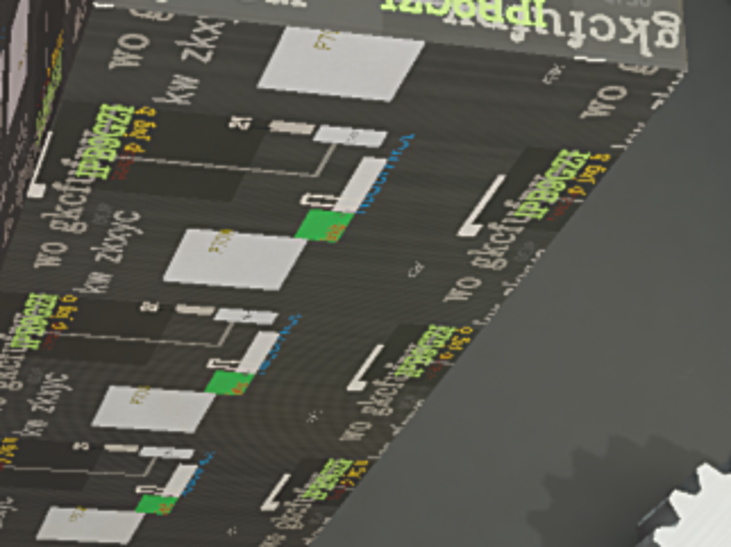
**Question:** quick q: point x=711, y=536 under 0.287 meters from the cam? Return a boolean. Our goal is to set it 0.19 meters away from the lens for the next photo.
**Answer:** false

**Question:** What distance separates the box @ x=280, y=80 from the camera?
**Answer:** 0.3 meters

